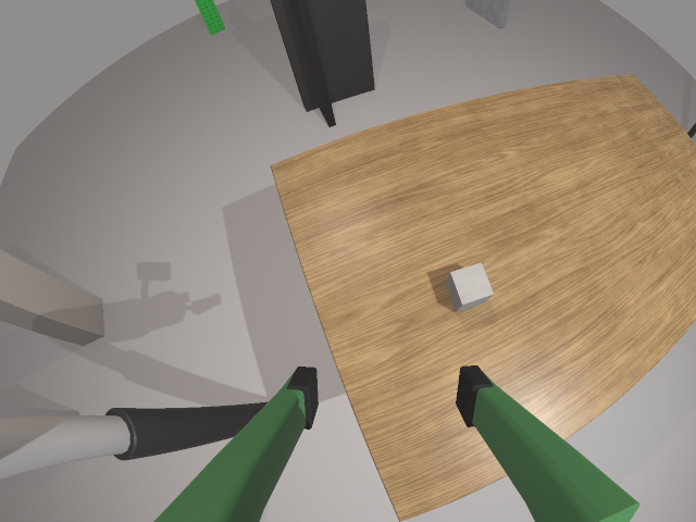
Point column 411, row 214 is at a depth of 45.3cm.
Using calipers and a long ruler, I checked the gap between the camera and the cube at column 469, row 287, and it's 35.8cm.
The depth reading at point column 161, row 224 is 153.8cm.
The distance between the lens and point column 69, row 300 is 114.5cm.
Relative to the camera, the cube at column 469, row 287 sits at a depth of 35.8cm.
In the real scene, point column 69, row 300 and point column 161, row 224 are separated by 67.3cm, point to point.
